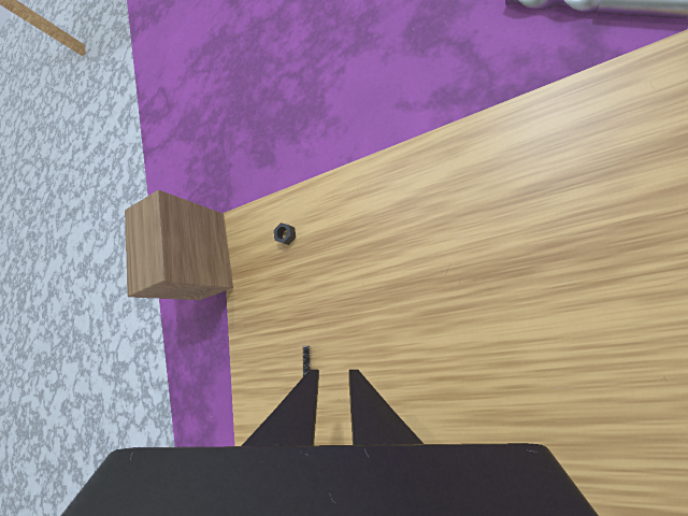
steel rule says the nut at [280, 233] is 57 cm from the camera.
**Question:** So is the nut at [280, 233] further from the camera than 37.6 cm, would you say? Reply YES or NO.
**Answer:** YES

